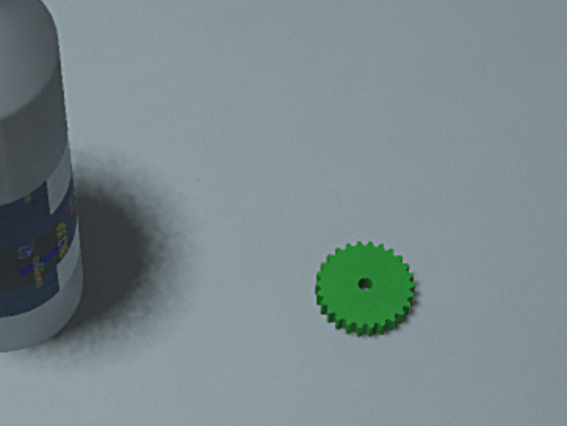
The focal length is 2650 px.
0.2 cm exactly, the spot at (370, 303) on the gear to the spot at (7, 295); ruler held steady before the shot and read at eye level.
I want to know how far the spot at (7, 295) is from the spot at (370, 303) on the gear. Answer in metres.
I think there's been a mix-up: it looks like 0.2 meters, not 0.2 cm.

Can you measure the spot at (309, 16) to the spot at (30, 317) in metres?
0.27 meters

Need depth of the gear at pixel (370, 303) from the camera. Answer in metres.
1.45 meters

